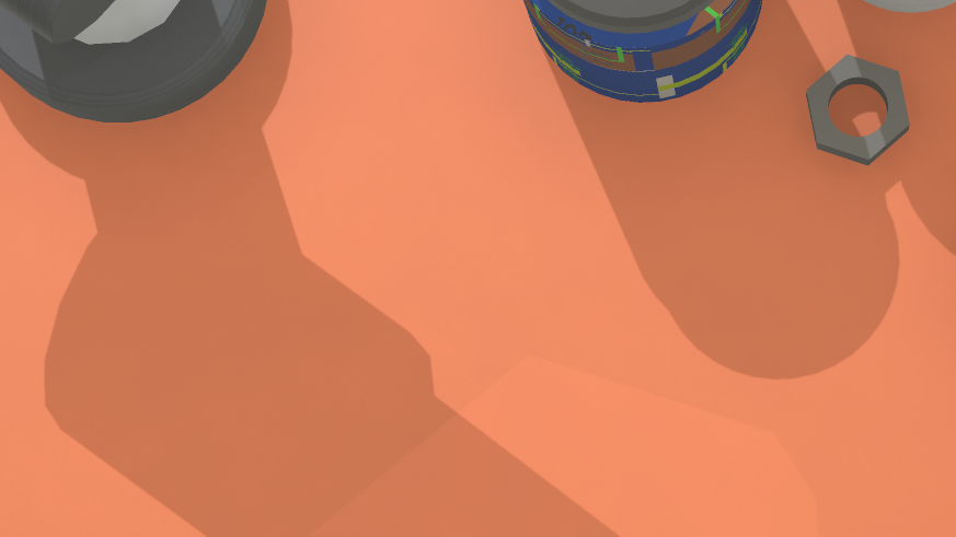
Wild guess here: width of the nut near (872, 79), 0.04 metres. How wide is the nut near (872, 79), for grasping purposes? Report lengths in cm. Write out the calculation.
Depth: about 129.6 cm
Endpoints: (812, 119), (904, 100)
Size in the image = sqrt((904 - 812)^2 + (119 - 100)^2) = 94 px
Focal length: about 4780 px
Actual size = depth * size in the image / focal length = 129.6 * 94 / 4780 = 2.5 cm
